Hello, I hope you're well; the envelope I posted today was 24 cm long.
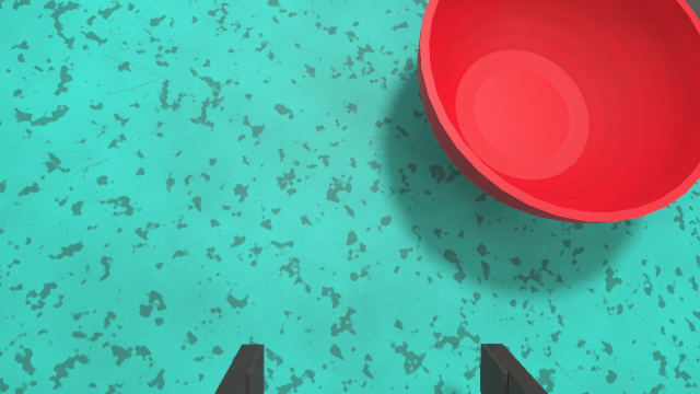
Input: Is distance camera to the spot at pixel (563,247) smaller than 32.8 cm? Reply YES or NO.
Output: YES
